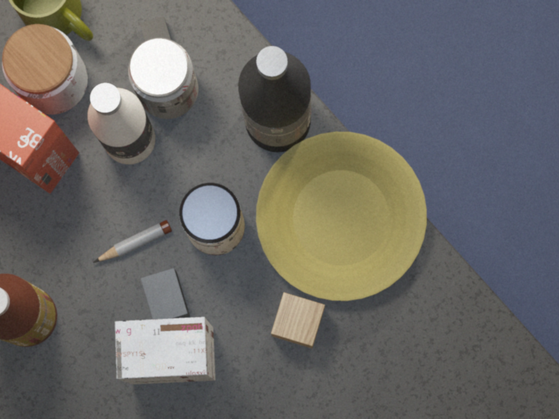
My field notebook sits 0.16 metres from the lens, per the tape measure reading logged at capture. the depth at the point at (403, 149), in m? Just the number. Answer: 2.72
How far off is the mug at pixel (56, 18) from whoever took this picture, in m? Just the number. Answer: 1.9
